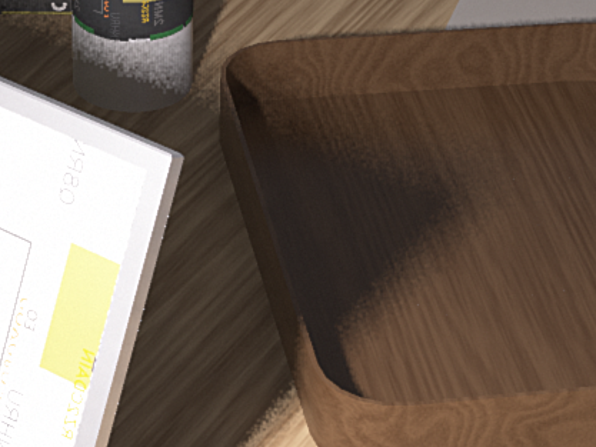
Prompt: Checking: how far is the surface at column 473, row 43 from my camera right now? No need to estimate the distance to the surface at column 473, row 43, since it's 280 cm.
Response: 280 cm

